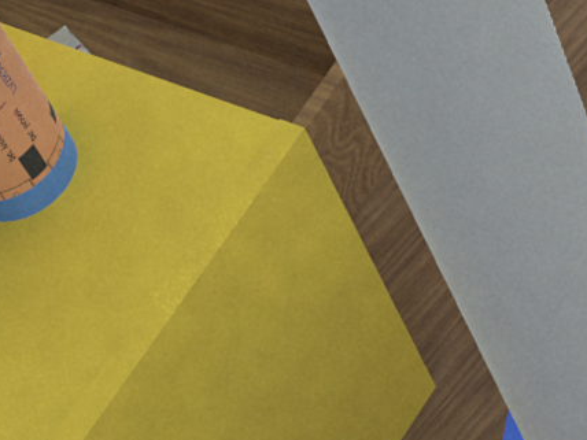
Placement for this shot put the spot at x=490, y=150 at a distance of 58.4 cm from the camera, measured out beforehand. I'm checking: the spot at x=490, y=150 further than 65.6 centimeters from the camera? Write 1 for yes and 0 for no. 0
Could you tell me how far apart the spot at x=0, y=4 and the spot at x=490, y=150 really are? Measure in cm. about 45.1 centimeters
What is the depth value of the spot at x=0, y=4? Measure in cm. about 99.3 centimeters
